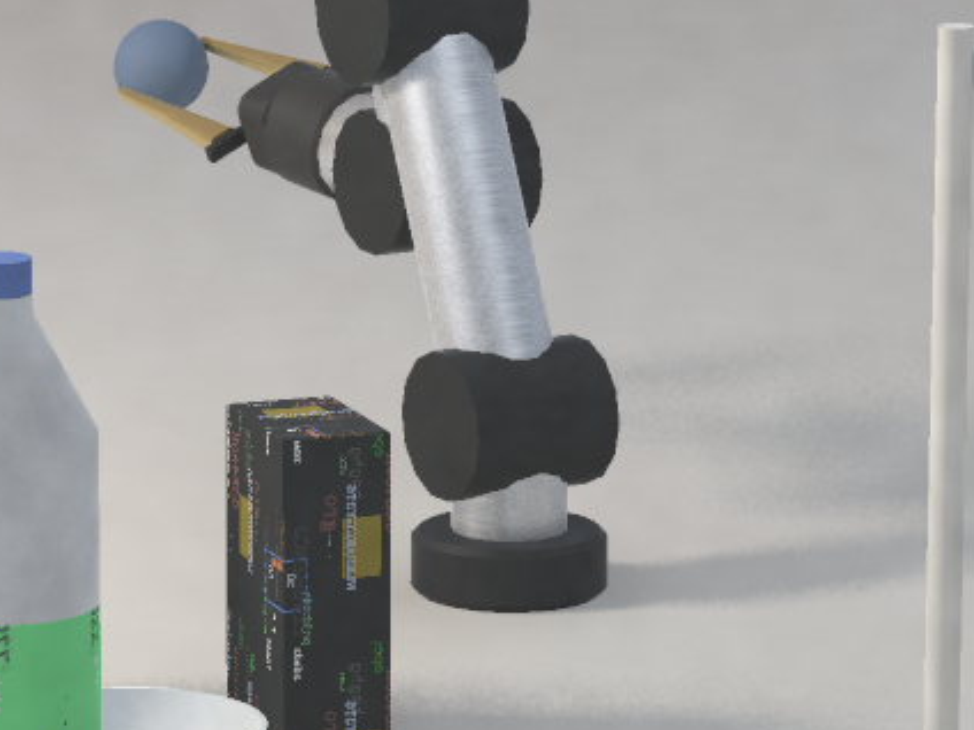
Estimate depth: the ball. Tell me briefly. About 3.69 metres.
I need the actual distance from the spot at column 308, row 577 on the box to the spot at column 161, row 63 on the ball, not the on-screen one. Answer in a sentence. I'd say 0.69 metres.
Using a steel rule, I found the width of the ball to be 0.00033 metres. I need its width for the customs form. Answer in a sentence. Roughly 0.05 metres. The 0.00033 metres figure must have the wrong number or unit.
